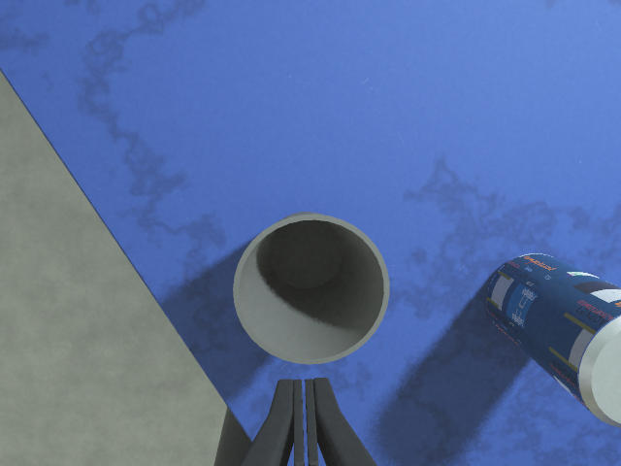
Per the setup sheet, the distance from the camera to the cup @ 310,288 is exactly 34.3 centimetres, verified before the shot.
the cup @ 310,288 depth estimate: 34.3 centimetres
